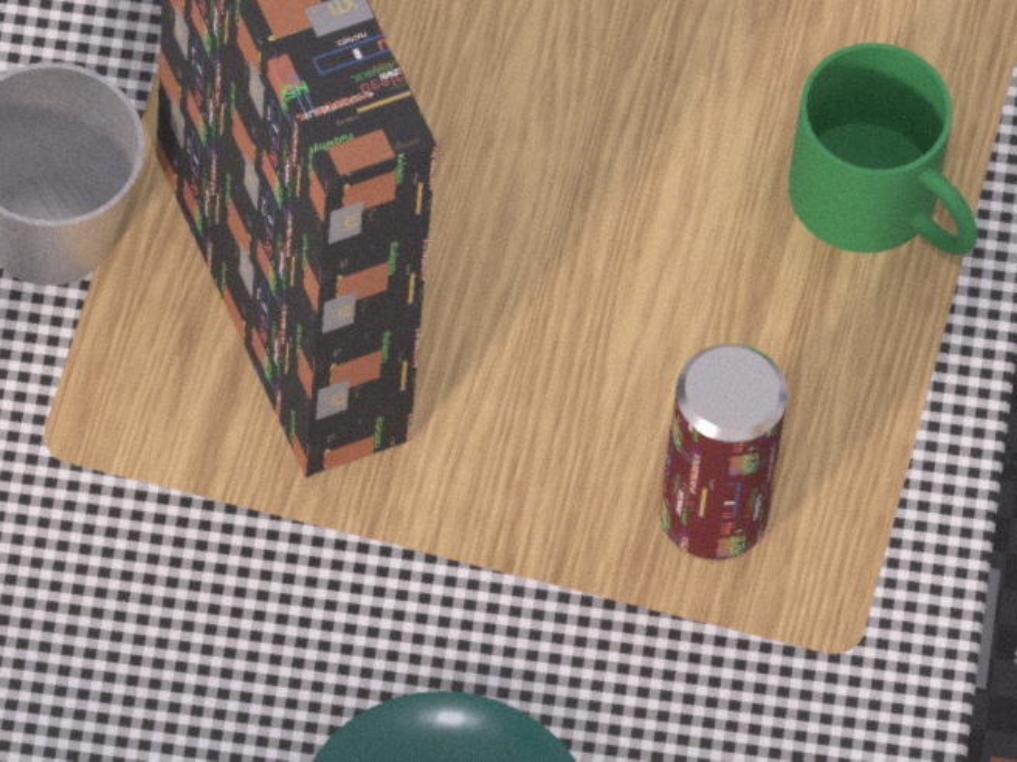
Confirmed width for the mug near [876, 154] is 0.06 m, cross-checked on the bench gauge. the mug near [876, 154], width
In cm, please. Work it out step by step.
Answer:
Physical span = 6.0 cm (your figure)
So the width is 6.0 cm.
